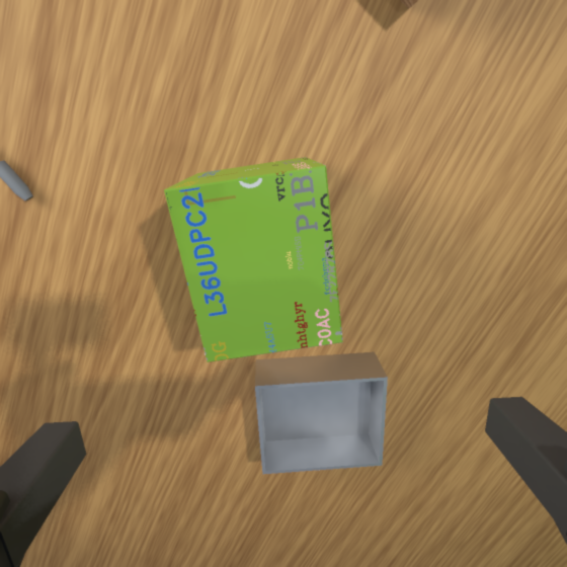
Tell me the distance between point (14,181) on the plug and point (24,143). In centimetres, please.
2.7
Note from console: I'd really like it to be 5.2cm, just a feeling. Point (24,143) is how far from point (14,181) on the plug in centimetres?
2.7
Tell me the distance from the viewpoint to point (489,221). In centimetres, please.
29.4
